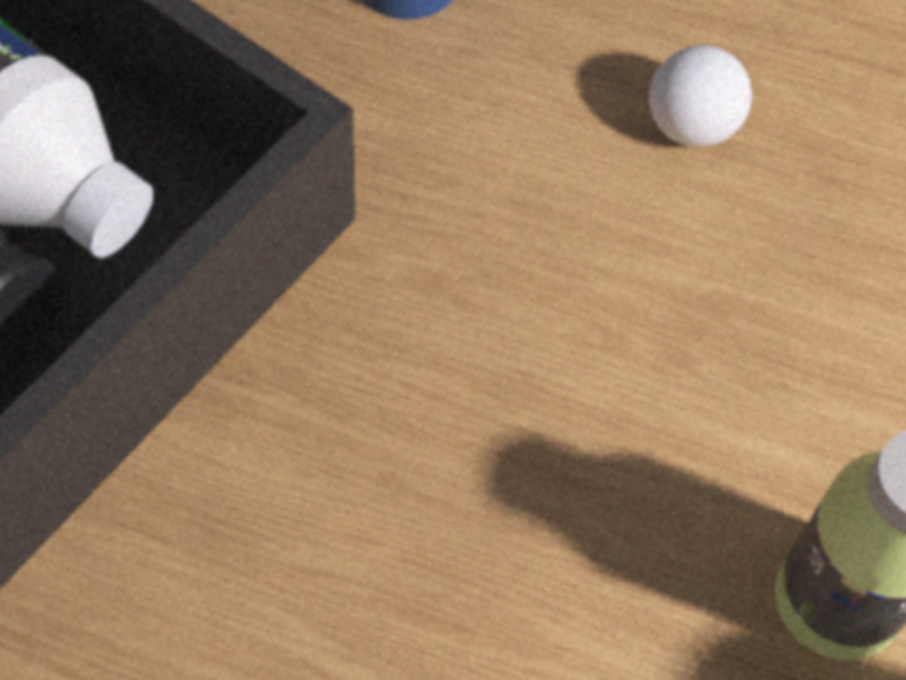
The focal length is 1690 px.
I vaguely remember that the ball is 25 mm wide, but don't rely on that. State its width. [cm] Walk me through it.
Depth: about 66.2 cm
Edges: (664, 131), (735, 60)
Span in pixels = sqrt((735 - 664)^2 + (131 - 60)^2) = 100 px
Real span = depth * span in pixels / focal length = 66.2 * 100 / 1690 = 3.9 cm
